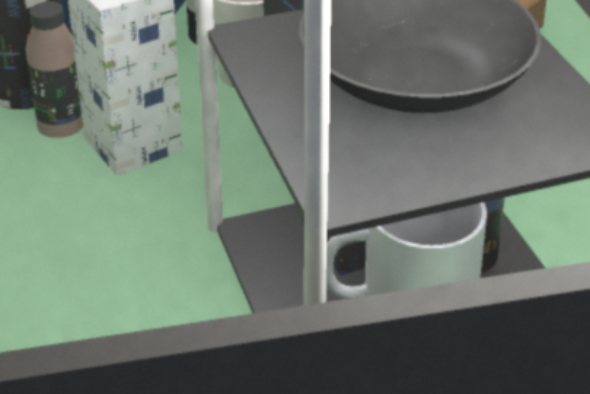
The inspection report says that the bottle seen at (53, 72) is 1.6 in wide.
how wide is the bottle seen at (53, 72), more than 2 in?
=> nope
